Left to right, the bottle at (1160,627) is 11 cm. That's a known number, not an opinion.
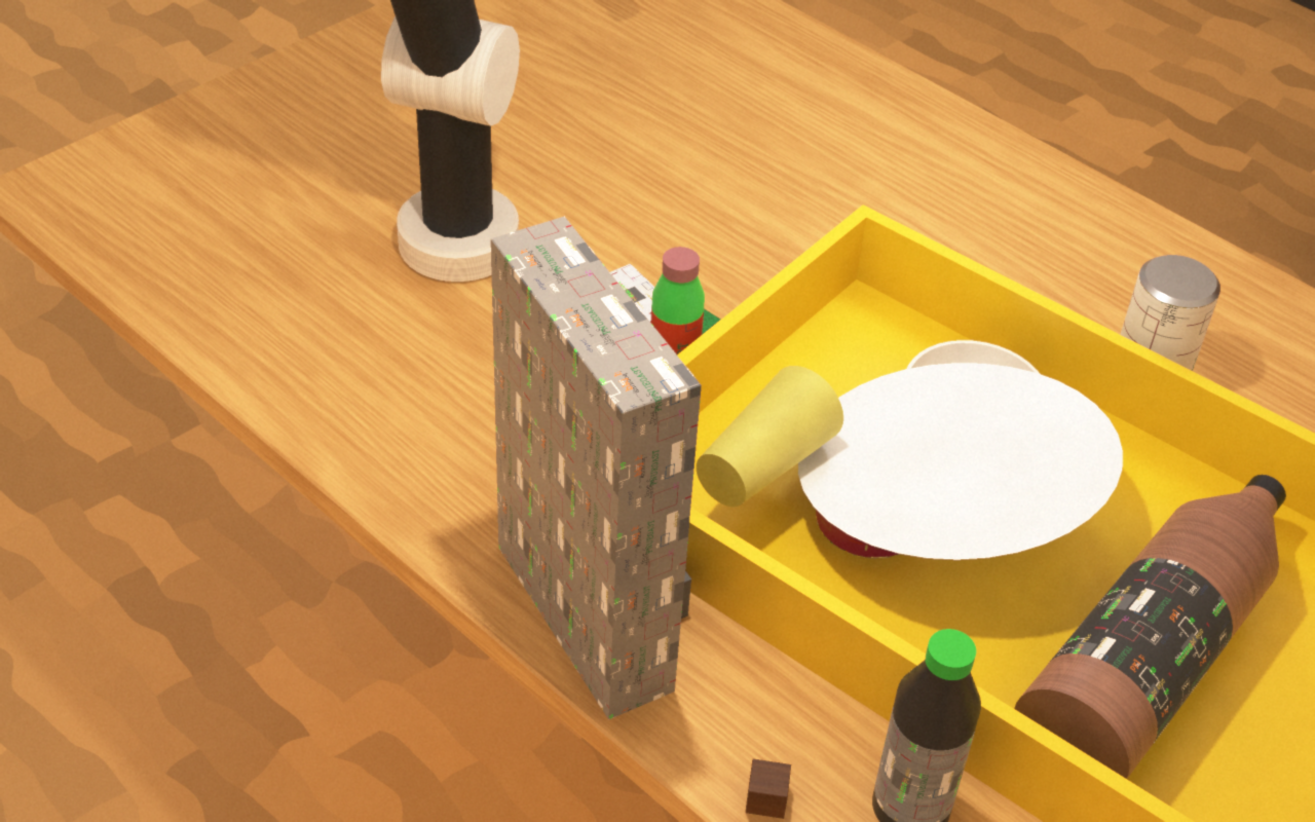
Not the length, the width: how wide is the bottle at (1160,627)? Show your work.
Real size = 11.0 cm (your figure)
Answer: 11.0 cm
